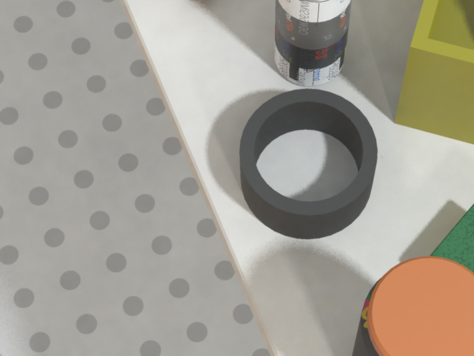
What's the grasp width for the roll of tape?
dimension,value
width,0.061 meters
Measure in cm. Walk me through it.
Actual size = 6.1 cm (your figure)
Answer: 6.1 cm
